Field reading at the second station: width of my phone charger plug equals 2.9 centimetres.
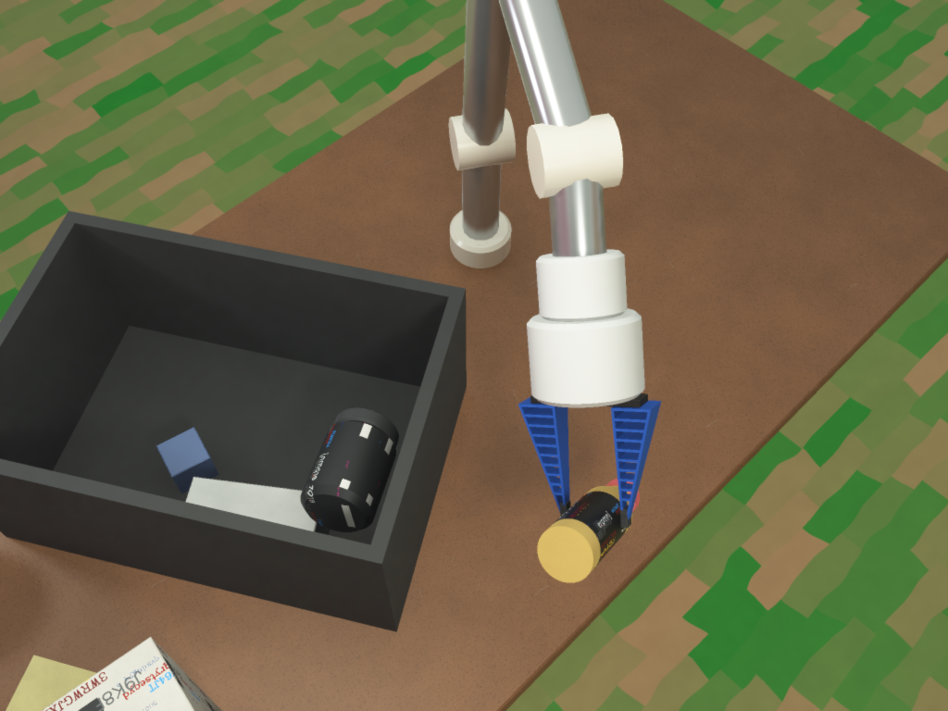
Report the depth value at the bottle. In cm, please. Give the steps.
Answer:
Physical span: about 4.0 cm
Edge pixels: (567, 511), (607, 551)
Span in the image = sqrt((607 - 567)^2 + (551 - 511)^2) = 57 px
Focal length: about 960 px
Depth = focal length * physical span / span in the image = 960 * 4.0 / 57 = 67.4 cm
